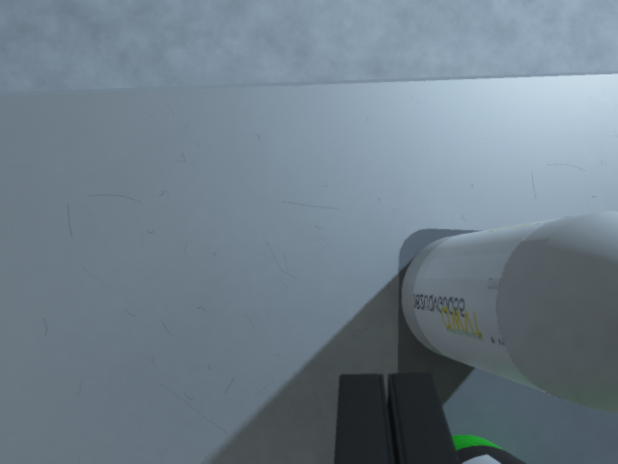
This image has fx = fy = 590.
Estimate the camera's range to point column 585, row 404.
Roughly 138 mm.
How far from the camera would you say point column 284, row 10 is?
Roughly 1044 mm from the viewpoint.
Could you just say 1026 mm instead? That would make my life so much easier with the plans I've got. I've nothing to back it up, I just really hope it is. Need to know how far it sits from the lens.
1044 mm from the camera.
